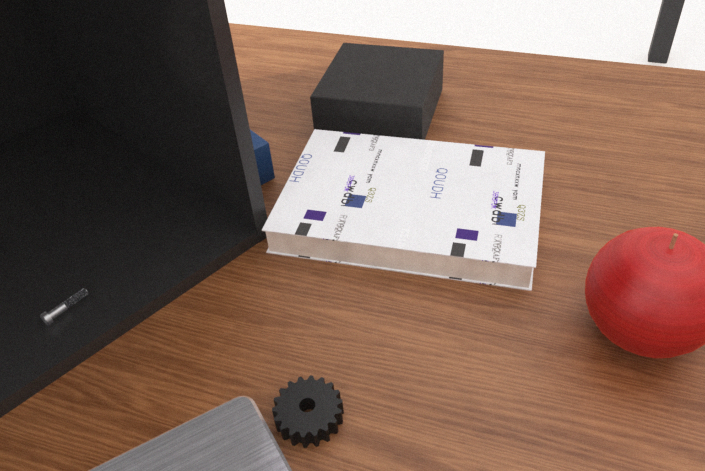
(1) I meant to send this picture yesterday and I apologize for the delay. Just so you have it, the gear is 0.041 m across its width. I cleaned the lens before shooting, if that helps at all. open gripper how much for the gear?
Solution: 0.041 m.
